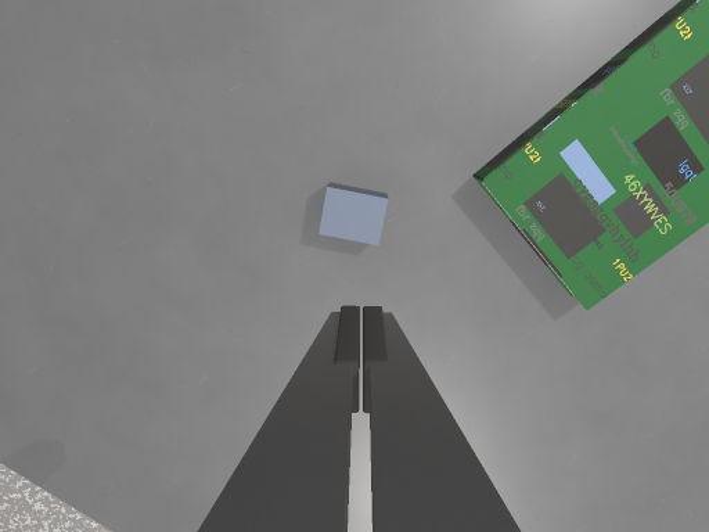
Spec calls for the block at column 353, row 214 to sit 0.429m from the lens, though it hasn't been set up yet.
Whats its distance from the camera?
Depth: 0.383m.
